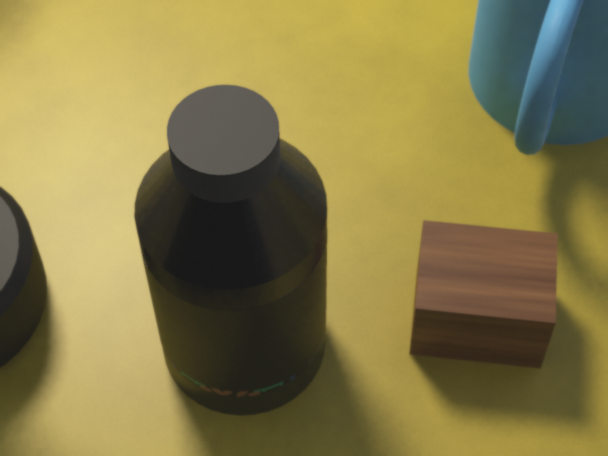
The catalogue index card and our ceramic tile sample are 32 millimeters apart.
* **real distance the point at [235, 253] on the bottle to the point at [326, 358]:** 98 millimeters.
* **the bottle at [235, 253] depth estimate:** 356 millimeters.
